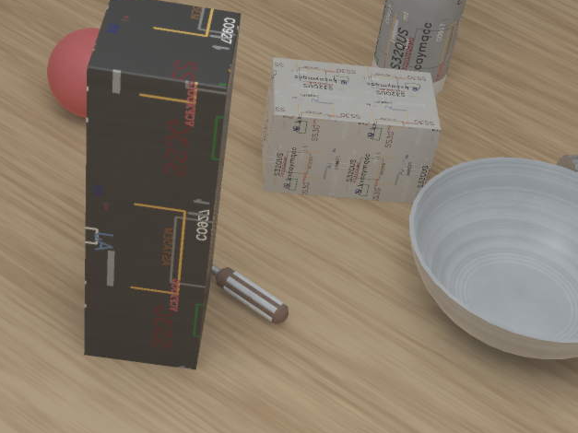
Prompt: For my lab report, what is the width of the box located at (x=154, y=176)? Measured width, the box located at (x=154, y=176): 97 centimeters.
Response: About 7.2 centimeters, going by the photo. Is 97 centimeters a typo?

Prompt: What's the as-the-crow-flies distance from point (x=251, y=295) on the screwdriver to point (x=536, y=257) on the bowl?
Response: approximately 21.7 centimeters

